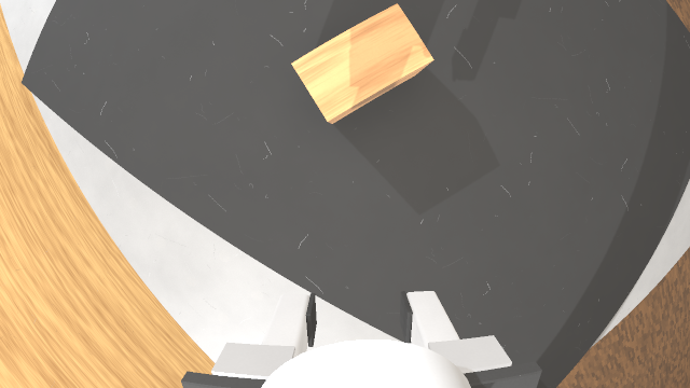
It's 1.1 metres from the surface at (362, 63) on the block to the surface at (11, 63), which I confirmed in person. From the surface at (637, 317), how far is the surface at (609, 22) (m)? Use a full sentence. The surface at (637, 317) and the surface at (609, 22) are 2.208 m apart.
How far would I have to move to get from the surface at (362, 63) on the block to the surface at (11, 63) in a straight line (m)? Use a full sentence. The straight-line distance between the surface at (362, 63) on the block and the surface at (11, 63) is 1.1 m.
